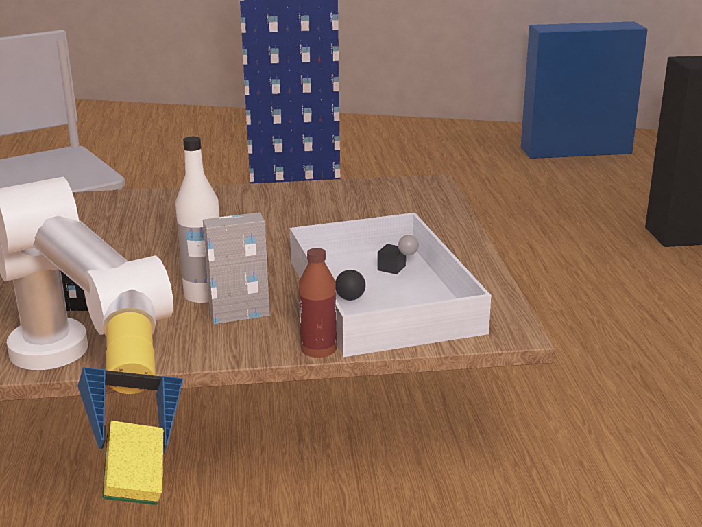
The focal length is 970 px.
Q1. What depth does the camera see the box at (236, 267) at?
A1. 66.1 inches

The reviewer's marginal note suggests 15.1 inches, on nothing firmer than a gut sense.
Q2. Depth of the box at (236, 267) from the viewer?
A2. 66.1 inches

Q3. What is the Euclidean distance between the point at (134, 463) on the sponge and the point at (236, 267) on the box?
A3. 21.4 inches

